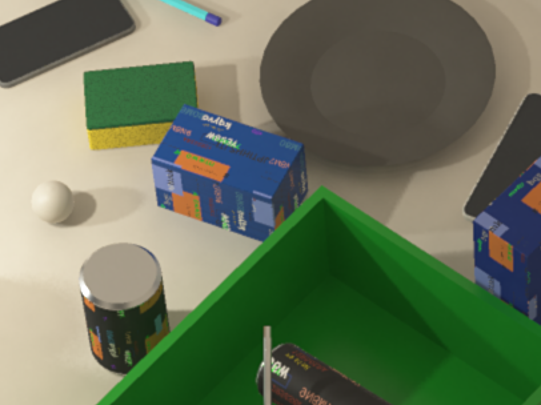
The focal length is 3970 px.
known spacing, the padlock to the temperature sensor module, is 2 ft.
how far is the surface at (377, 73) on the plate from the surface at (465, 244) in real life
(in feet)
0.7 ft
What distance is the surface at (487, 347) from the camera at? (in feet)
11.6 ft
